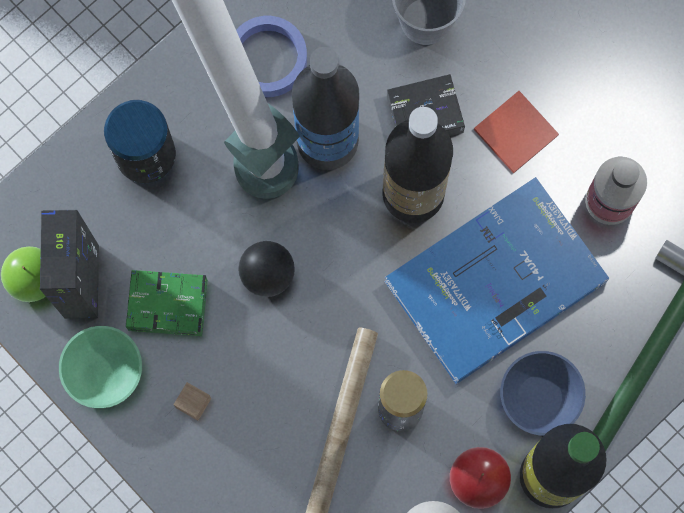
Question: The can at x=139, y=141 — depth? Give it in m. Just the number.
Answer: 2.07

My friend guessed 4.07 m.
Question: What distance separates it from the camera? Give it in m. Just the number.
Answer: 2.07

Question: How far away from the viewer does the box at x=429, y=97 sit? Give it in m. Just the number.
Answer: 2.16

